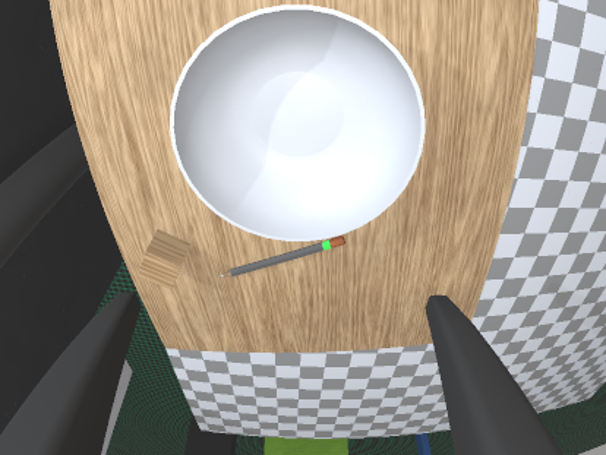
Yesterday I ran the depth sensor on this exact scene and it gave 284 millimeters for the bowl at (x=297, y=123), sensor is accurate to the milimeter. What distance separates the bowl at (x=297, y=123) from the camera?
That's given as 284 millimeters.
